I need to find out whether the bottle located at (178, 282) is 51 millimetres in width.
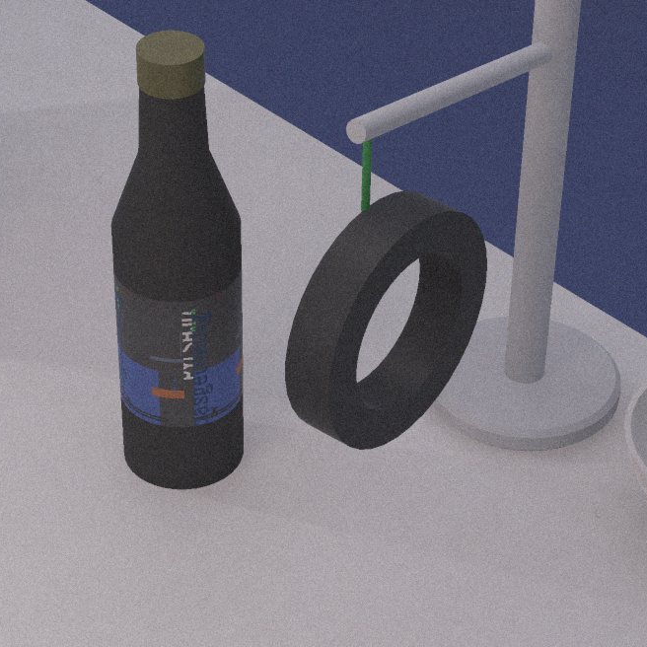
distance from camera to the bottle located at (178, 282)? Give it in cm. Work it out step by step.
Actual size: about 5.8 cm
Edge pixels: (114, 260), (241, 258)
Size in the image = sqrt((241 - 114)^2 + (260 - 258)^2) = 127 px
Focal length: about 2180 px
Distance = focal length * actual size / size in the image = 2180 * 5.8 / 127 = 99.6 cm
